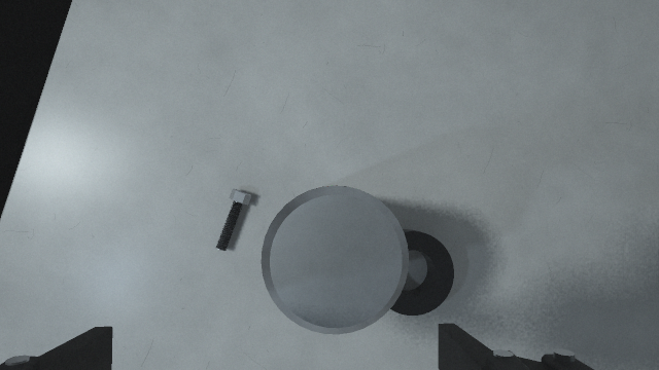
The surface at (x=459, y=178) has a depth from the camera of 0.309 meters.
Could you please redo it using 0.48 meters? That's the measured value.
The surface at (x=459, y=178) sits 0.48 meters from the camera.
